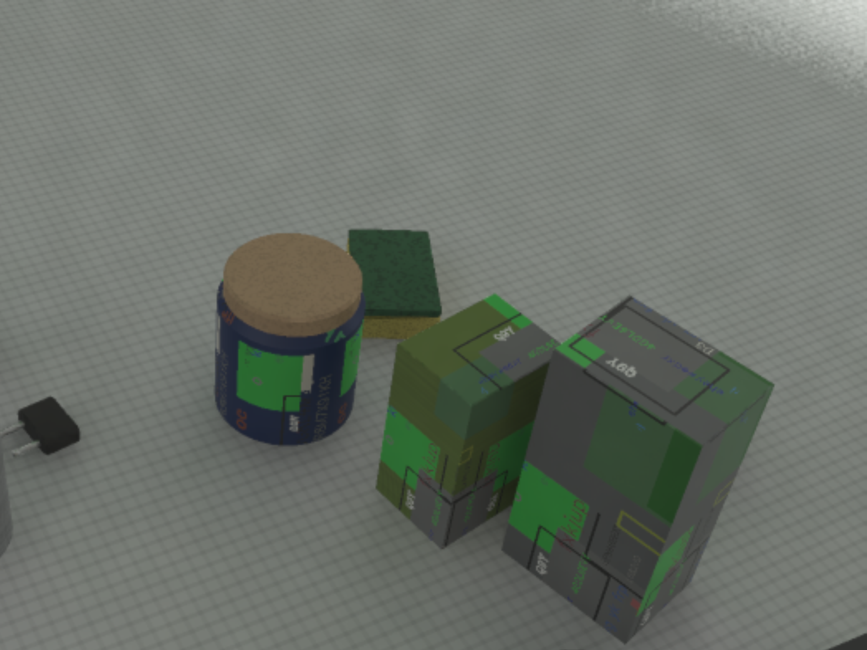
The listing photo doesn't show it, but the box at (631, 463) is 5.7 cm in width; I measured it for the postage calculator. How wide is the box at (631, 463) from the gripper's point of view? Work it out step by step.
Real size ≈ 5.7 cm (from the question)
There's nothing to calculate: the width is 5.7 cm.
